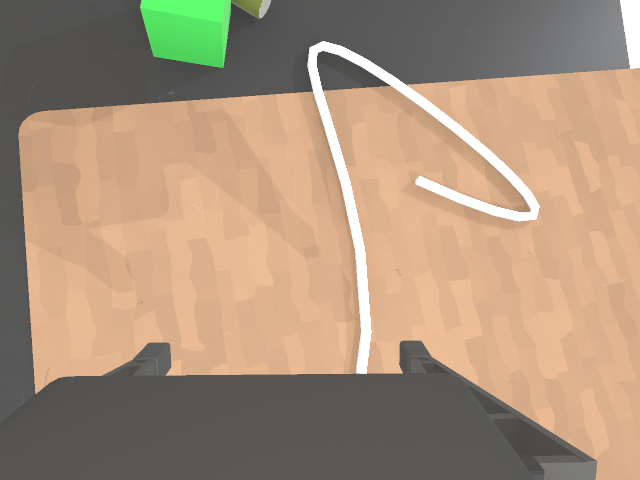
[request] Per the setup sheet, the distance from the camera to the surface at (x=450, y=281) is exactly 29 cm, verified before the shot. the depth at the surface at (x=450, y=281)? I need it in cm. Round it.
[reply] 29
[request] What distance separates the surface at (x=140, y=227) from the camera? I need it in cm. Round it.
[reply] 26
